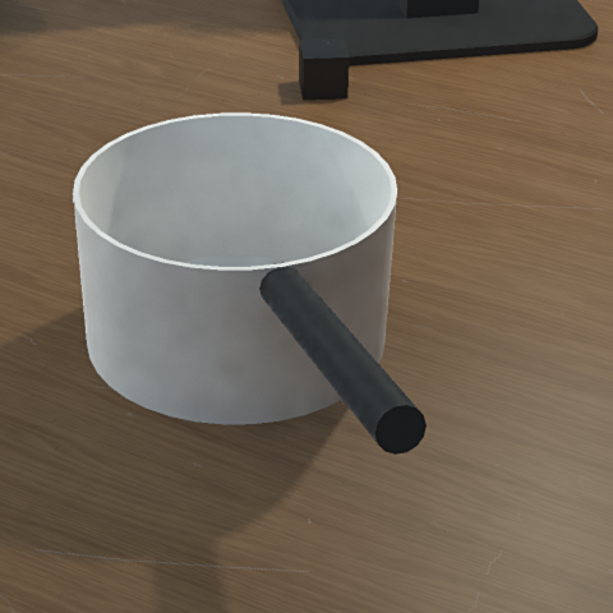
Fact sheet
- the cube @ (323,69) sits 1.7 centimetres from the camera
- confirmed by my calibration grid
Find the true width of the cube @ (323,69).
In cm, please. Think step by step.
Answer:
1.7 centimetres can't be right, so I'll go by the picture.
Distance ≈ 121.0 cm
Edge pixels: (299, 69), (348, 69)
Size in pixels = 348 - 299 = 49 px
Focal length ≈ 1760 px
Real size = distance × size in pixels / focal length = 121.0 × 49 / 1760 = 3.4 cm
